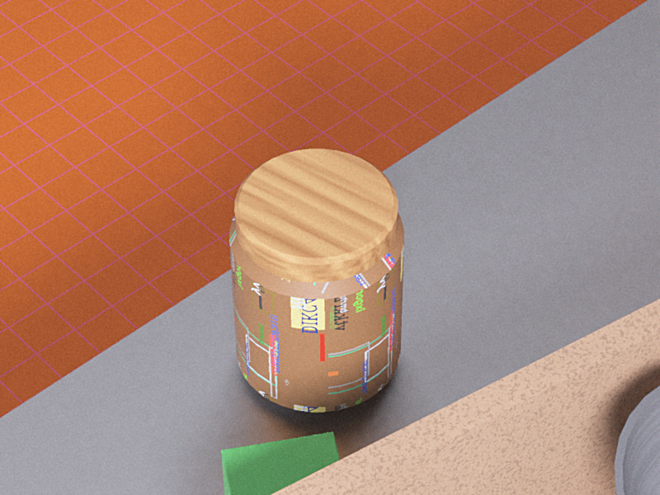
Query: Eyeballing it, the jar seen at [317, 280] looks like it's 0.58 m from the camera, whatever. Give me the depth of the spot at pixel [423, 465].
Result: Approx. 0.697 m.
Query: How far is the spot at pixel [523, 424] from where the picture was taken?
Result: Approx. 0.718 m.
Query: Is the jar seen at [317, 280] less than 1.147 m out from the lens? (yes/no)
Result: Yes.
